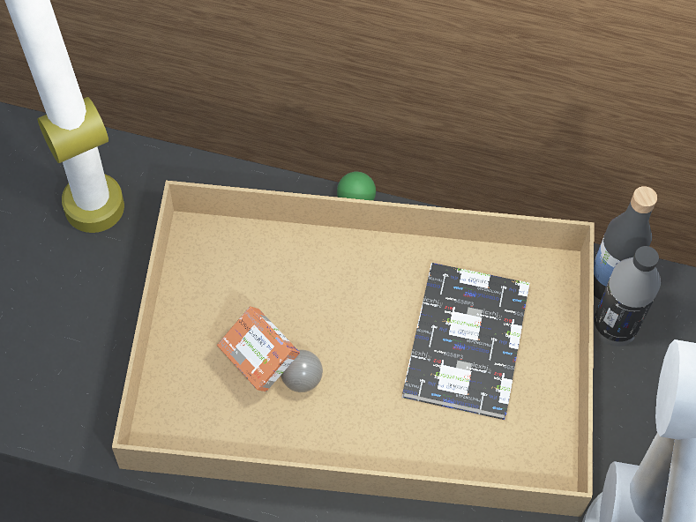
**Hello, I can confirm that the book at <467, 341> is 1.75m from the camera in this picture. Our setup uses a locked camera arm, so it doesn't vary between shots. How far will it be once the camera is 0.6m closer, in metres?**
1.15

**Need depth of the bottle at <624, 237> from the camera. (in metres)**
1.68

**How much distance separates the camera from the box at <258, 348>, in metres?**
1.68

